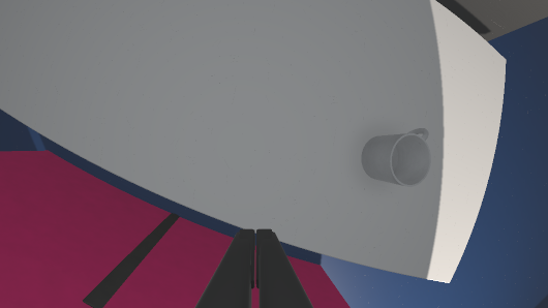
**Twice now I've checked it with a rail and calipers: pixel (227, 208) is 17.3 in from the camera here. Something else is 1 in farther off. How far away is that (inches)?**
18.3 in

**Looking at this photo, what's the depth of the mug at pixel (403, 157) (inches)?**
17.9 in

